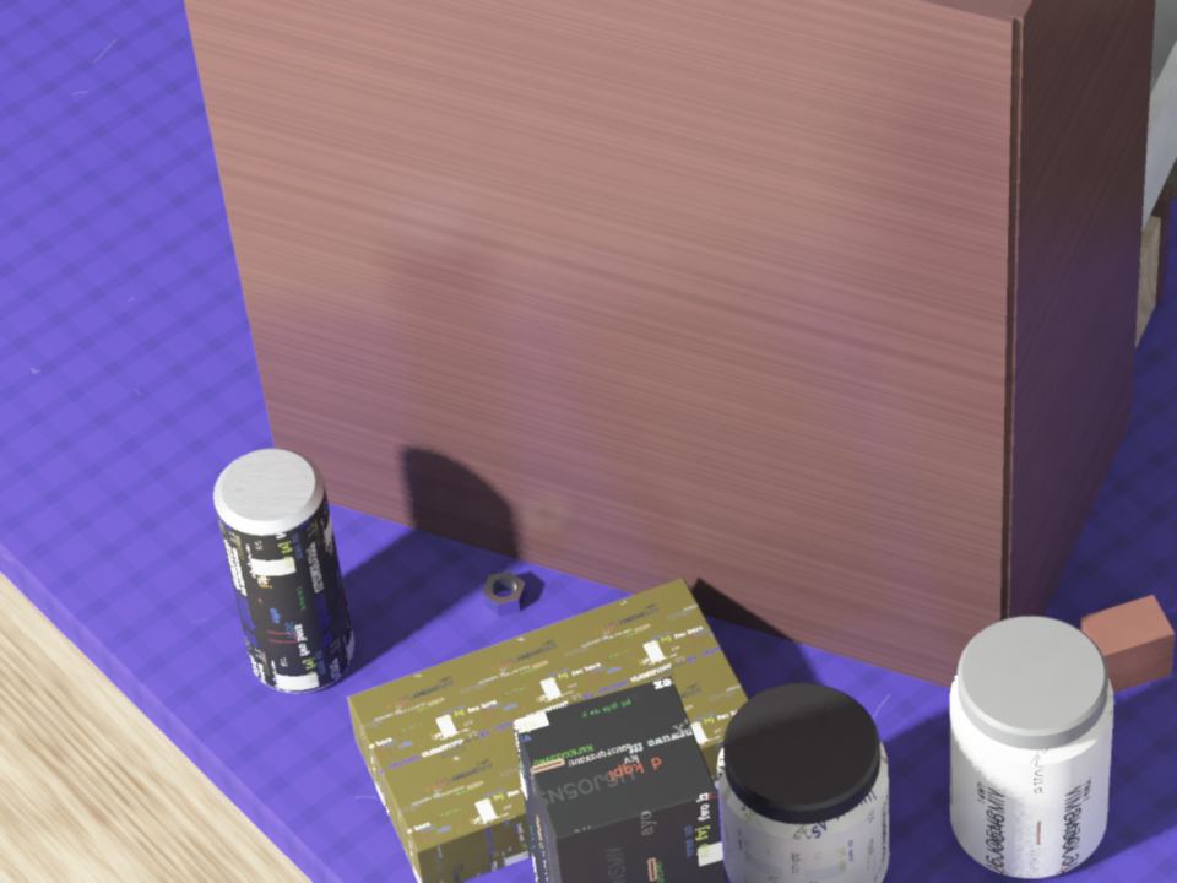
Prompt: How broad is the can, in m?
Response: about 0.05 m

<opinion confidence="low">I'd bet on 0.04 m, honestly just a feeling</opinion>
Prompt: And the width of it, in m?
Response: about 0.05 m

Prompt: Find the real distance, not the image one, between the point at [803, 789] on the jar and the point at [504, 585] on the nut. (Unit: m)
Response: about 0.26 m

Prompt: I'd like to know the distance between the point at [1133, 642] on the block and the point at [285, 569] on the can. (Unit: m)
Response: about 0.41 m

